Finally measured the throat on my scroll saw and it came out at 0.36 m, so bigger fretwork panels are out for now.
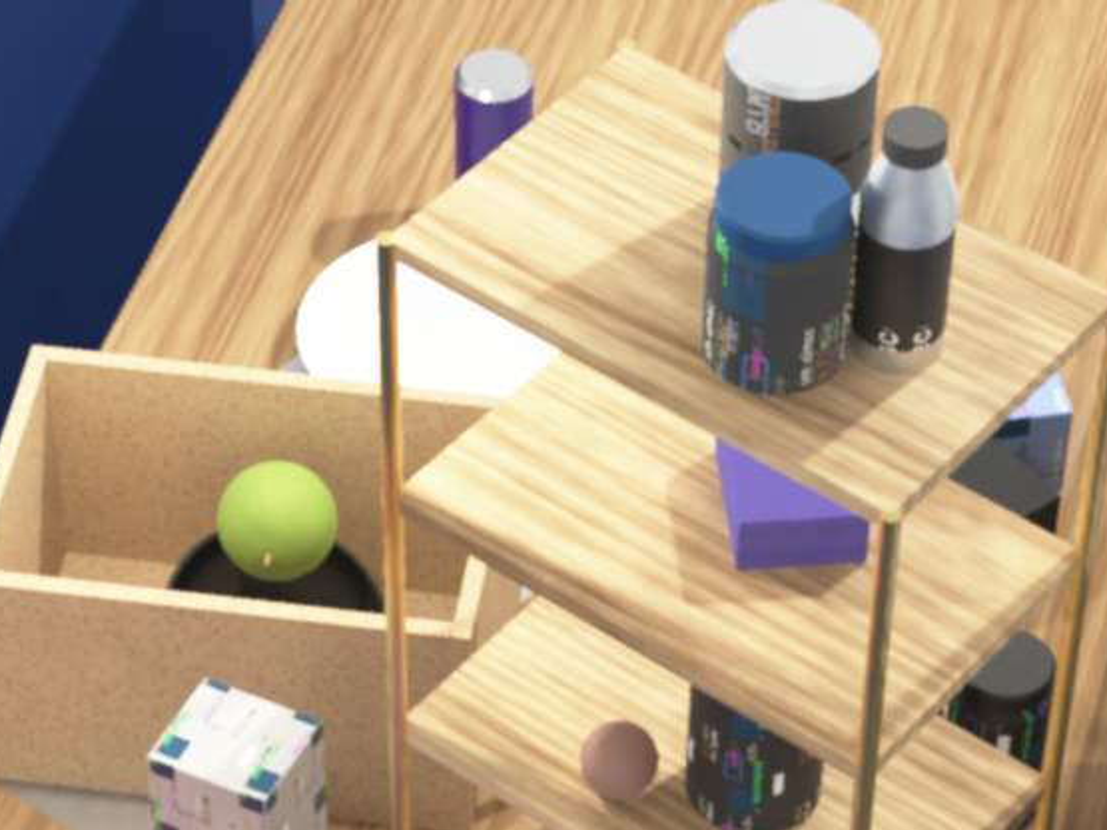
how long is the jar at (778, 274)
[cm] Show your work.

Depth ≈ 198.0 cm
Edge pixels: (773, 394), (785, 153)
Size in the image = √((785 − 773)² + (394 − 153)²) = 241 px
Focal length ≈ 4250 px
Real size = depth × size in the image / focal length = 198.0 × 241 / 4250 = 11.2 cm
